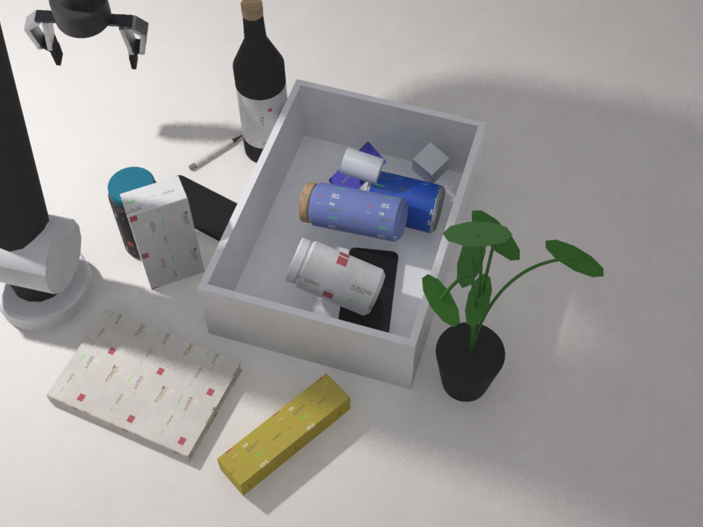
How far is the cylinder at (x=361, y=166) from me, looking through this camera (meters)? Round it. approx. 1.4 m
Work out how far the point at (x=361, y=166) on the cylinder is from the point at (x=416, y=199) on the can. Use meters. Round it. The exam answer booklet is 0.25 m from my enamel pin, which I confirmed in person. approx. 0.1 m
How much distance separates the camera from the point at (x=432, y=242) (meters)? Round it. approx. 1.5 m
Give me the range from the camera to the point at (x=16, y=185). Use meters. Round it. approx. 1.3 m
